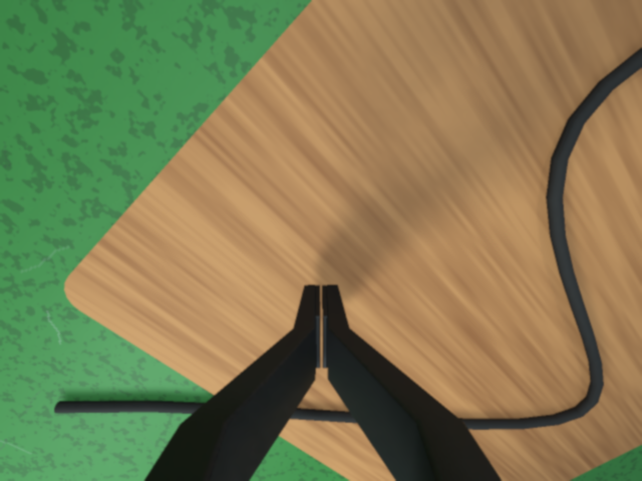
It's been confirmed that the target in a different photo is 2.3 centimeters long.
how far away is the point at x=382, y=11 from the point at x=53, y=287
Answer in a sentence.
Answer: I'd say 14.4 centimeters.
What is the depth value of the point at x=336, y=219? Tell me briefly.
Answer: Estimated at 11.2 centimeters.
